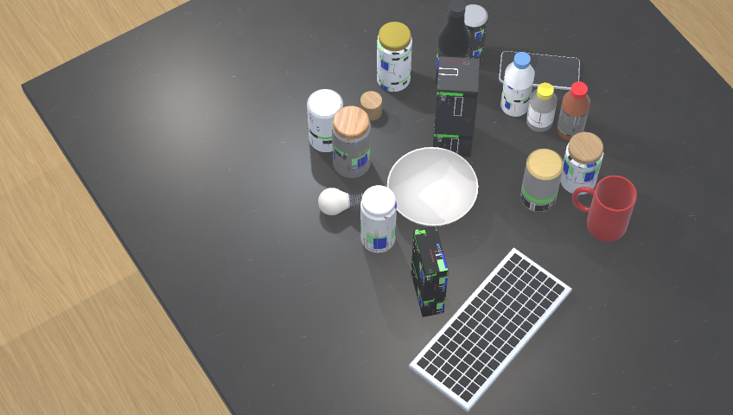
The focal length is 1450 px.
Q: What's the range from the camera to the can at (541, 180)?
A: roughly 2.57 m
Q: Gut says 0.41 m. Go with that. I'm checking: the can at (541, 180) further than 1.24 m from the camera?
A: yes
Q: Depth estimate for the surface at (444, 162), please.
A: roughly 2.7 m
